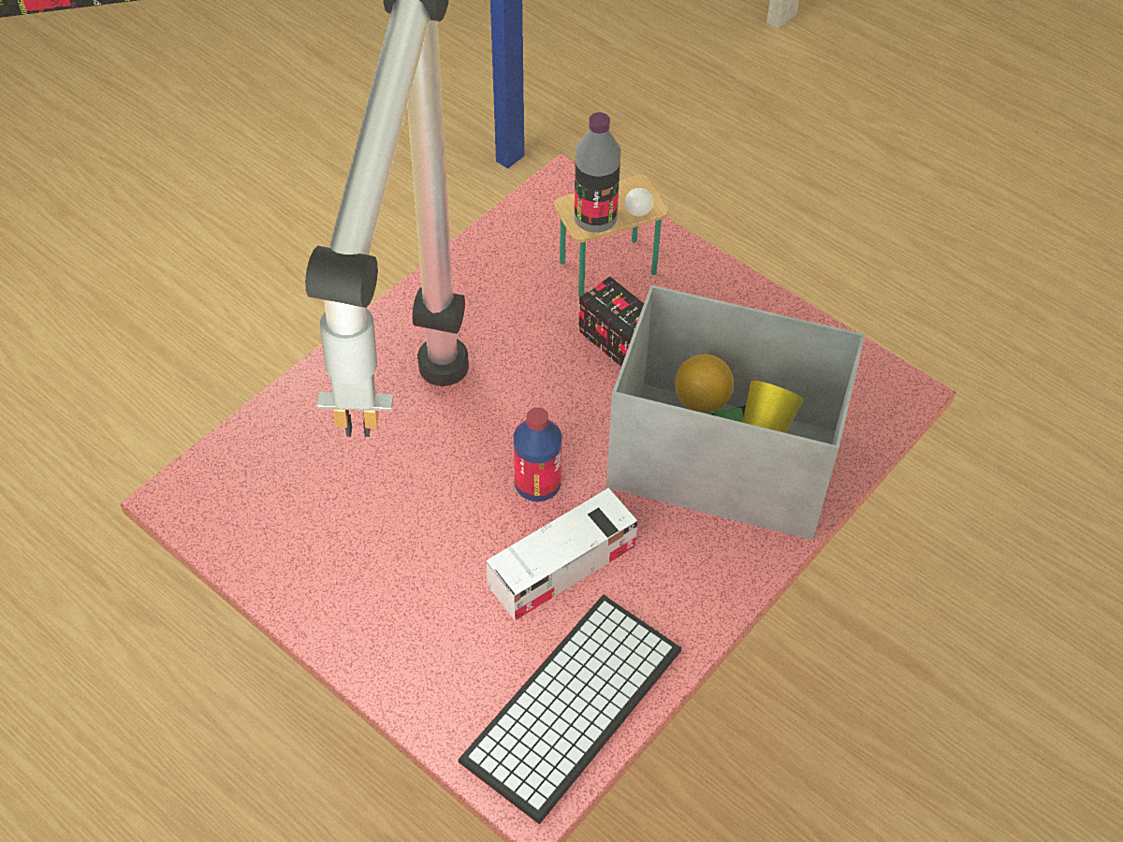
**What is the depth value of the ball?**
2.15 m

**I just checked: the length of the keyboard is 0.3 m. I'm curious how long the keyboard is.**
0.3 m

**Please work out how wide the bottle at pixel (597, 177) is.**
0.06 m

